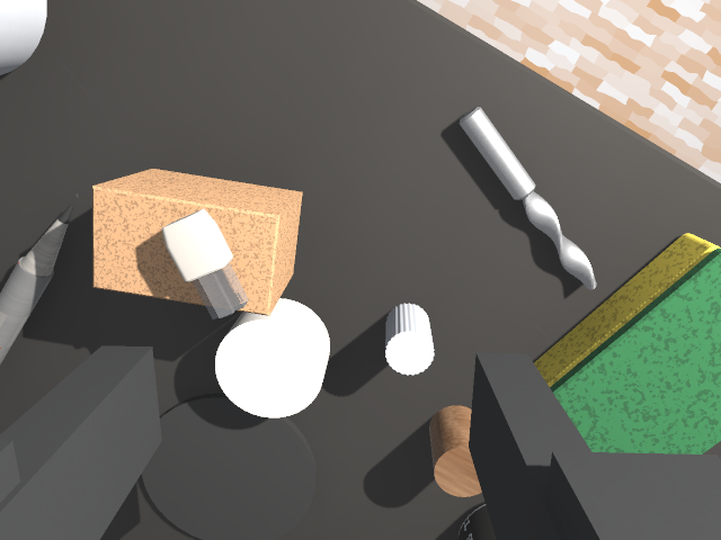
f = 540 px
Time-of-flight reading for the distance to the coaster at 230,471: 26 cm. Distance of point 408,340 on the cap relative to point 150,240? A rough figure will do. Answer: 10 cm
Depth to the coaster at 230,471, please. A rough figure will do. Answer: 26 cm
